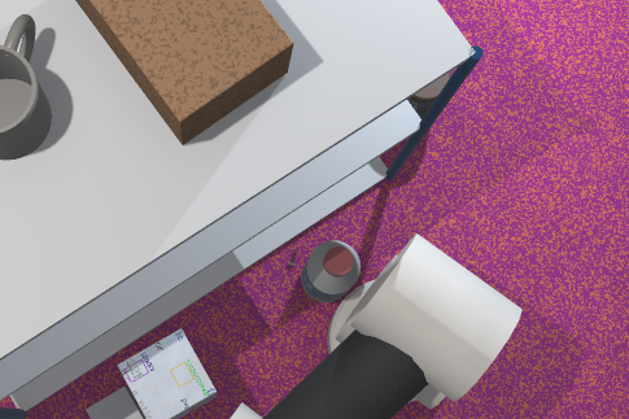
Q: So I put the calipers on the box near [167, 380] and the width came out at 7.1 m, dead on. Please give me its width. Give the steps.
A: 7.1 m can't be right, so I'll go by the picture.
Distance from the camera ~ 105.8 cm
Opposite edges: (135, 398), (200, 362)
Span in the image = sqrt((200 - 135)**2 + (398 - 362)**2) = 74 px
Focal length ~ 1110 px
True span = distance from the camera * span in the image / focal length = 105.8 * 74 / 1110 = 7.1 cm
